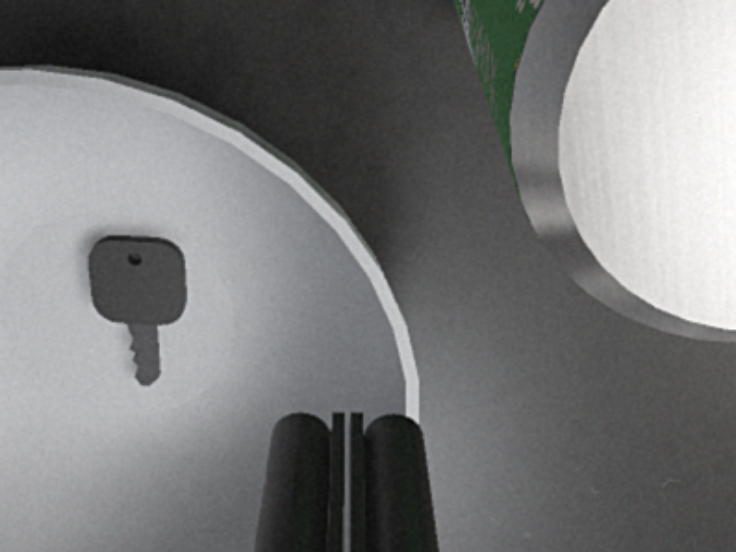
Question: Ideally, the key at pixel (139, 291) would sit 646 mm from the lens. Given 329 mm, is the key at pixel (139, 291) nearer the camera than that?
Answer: yep

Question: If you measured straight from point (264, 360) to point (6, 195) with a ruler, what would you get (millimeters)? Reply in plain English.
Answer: 84 mm

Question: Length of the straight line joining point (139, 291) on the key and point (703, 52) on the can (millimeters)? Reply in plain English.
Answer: Straight line: 187 mm.

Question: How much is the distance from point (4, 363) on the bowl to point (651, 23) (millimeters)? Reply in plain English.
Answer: It's about 227 mm.

